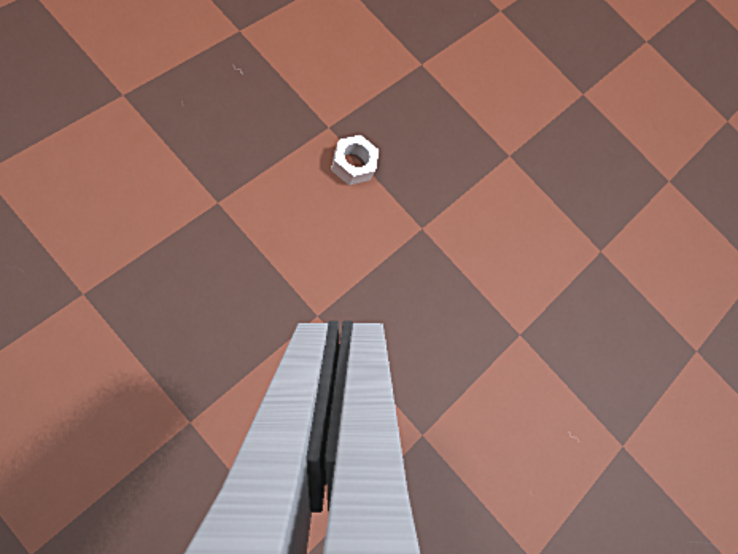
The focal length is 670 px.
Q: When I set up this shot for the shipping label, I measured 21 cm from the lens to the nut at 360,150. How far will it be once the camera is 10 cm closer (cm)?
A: 11 cm
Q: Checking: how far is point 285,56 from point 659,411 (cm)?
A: approximately 16.4 cm
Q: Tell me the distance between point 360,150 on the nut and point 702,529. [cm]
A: approximately 15.2 cm
